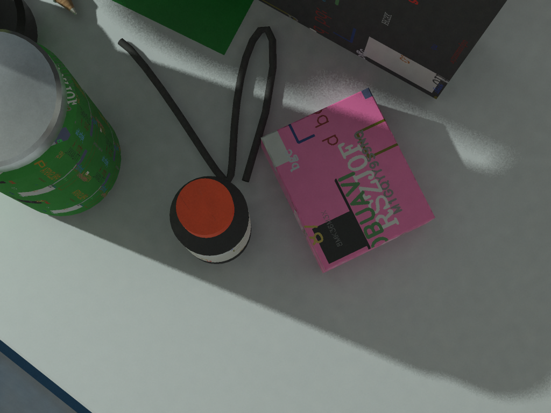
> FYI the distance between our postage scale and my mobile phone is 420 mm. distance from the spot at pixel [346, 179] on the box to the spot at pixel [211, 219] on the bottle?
111 mm.
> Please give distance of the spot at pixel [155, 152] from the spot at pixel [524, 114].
243 mm.
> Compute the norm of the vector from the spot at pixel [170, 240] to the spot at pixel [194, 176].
44 mm.
